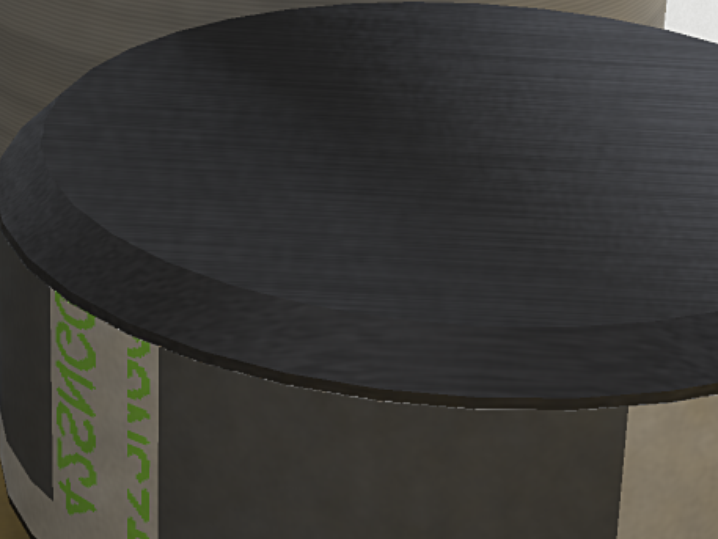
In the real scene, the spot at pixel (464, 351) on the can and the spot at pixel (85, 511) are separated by 0.039 m, point to point.
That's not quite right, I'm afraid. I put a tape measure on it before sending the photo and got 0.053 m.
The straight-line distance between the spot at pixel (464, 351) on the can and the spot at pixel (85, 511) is 0.053 m.
